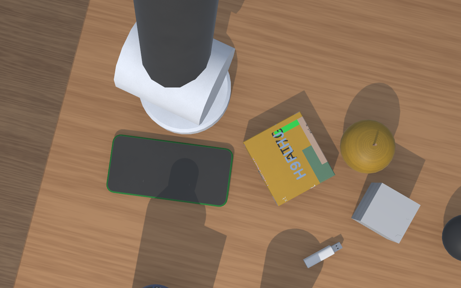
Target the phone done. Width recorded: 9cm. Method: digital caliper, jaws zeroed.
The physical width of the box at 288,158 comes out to 10cm.
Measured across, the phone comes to 9cm.
